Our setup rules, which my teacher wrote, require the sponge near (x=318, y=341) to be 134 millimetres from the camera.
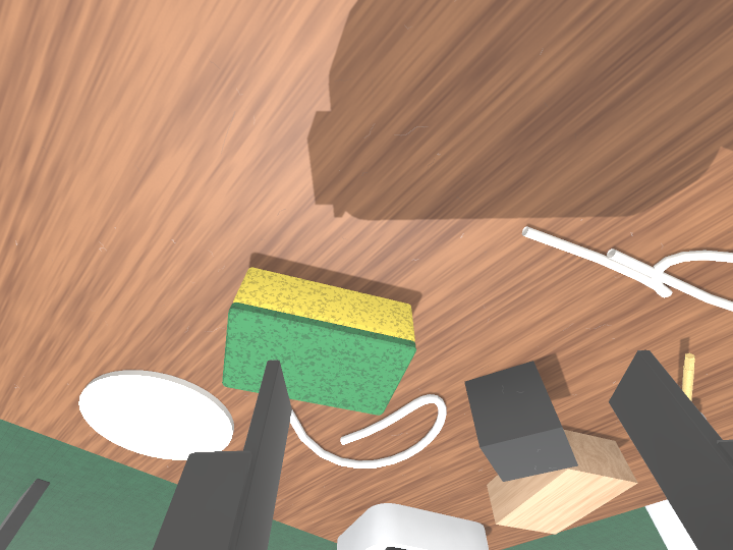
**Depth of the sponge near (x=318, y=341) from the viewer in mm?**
174

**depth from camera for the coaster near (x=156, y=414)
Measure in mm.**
263

